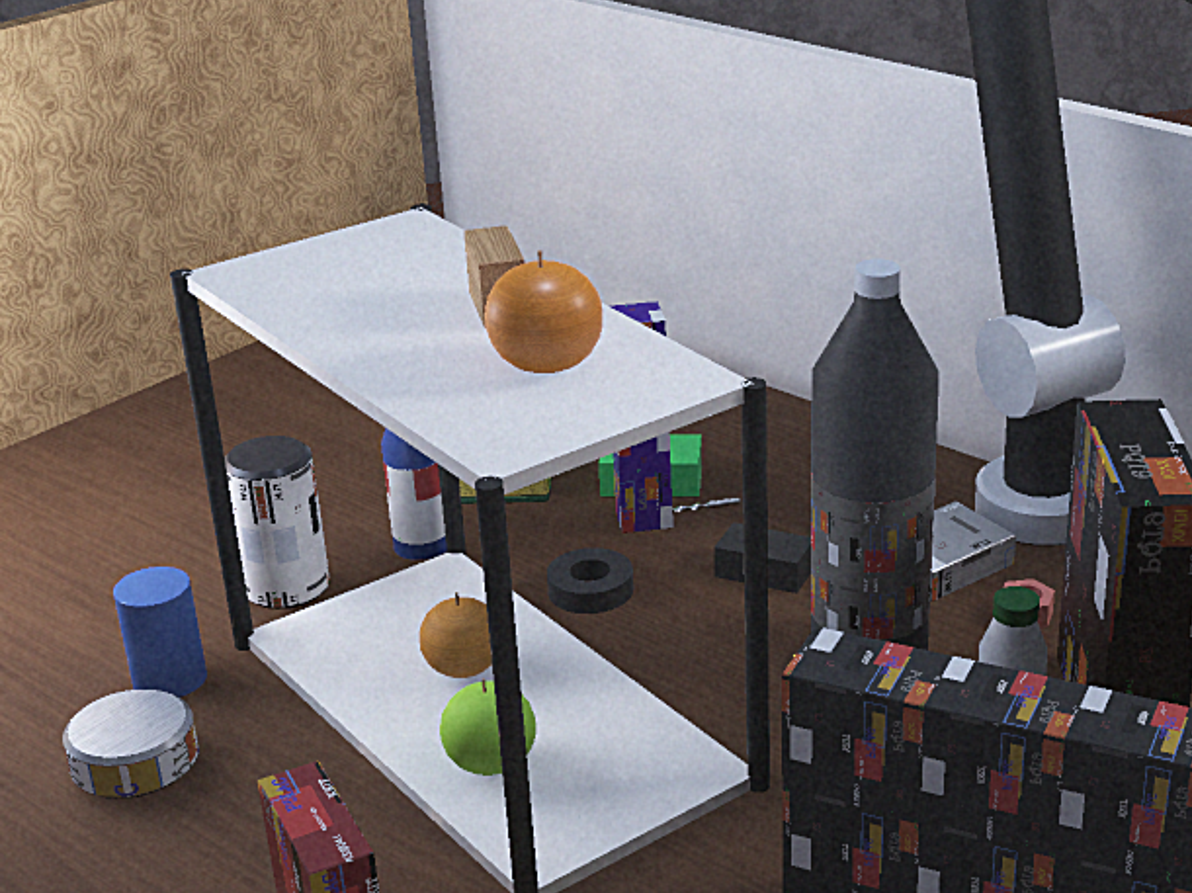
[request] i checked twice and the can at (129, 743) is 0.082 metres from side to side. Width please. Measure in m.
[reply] 0.082 metres
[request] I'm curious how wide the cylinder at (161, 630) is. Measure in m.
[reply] 0.052 metres
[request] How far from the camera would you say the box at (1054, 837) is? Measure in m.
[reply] 1.063 metres
